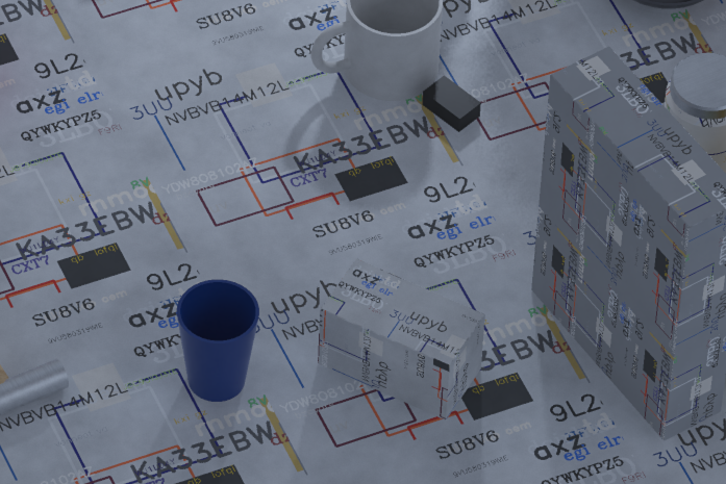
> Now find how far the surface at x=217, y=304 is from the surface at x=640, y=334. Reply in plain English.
Roughly 0.36 metres.
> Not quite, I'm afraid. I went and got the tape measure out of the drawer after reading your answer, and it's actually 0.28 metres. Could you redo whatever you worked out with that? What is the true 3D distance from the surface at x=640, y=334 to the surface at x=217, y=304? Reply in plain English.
It comes to 0.28 metres.
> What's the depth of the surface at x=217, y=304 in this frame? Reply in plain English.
That's 3.88 metres.
